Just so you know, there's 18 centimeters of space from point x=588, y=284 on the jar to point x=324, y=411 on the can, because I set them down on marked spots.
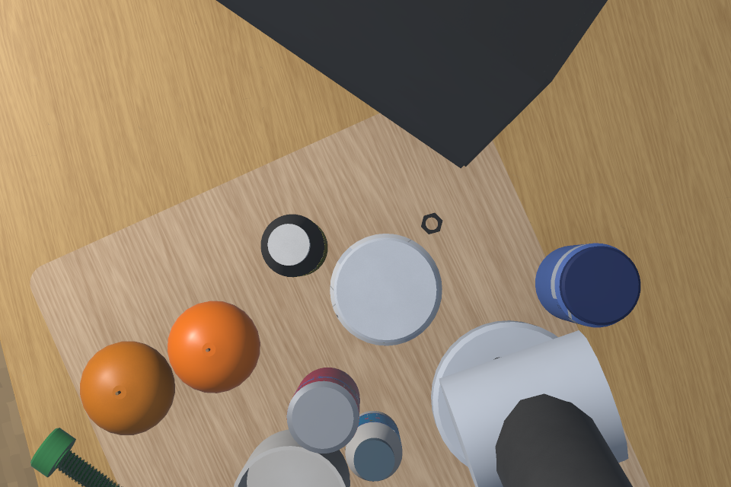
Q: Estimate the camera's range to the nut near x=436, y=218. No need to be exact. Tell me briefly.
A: 90 centimeters.
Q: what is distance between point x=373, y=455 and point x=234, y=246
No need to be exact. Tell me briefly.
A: Straight line: 20 centimeters.
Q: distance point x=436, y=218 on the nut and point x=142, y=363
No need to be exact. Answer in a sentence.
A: I get 23 centimeters.
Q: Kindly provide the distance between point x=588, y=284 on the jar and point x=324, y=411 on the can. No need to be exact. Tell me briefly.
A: Straight line: 18 centimeters.
